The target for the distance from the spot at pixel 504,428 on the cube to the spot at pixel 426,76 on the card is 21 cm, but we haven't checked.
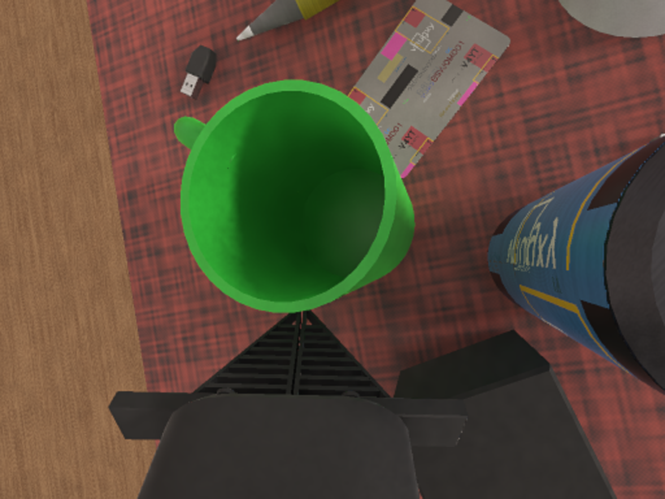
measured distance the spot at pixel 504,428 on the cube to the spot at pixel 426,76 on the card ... 16.6 cm
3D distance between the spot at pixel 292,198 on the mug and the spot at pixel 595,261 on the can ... 14.3 cm
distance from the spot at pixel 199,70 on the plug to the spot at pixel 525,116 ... 18.2 cm
